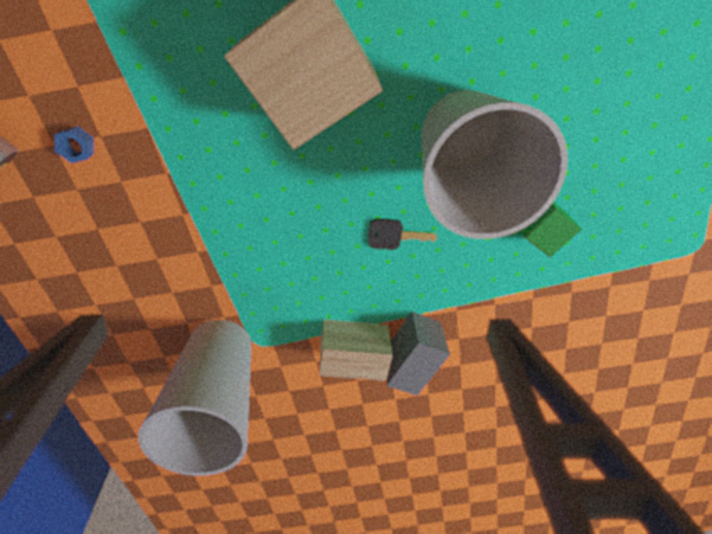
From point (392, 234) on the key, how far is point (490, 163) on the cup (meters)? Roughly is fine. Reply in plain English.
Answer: The distance is about 0.08 metres.
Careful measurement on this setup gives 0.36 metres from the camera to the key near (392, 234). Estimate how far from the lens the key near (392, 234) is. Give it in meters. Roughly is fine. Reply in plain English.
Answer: The camera is 0.36 metres from the key near (392, 234).
